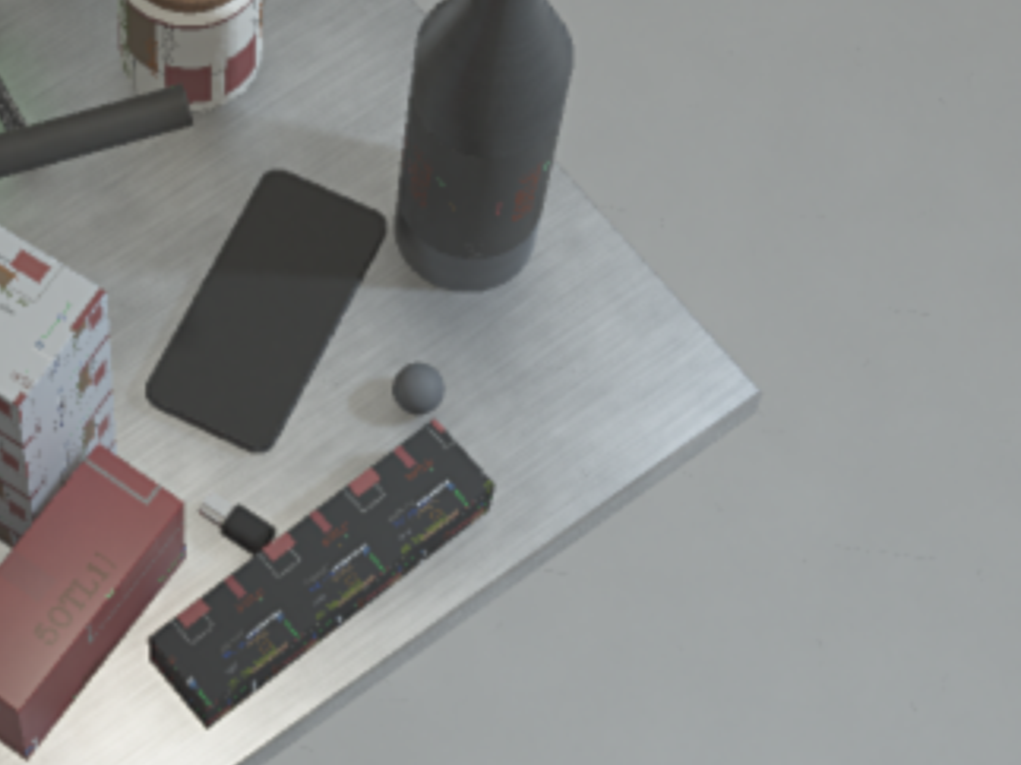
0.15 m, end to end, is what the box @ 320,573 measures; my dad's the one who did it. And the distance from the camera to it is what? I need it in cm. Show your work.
Physical size = 15.0 cm (given)
Opposite edges: (170, 689), (470, 456)
Apparent size = sqrt((470 - 170)^2 + (689 - 456)^2) = 380 px
Focal length: about 3050 px
Distance = focal length * physical size / apparent size = 3050 * 15.0 / 380 = 120.4 cm
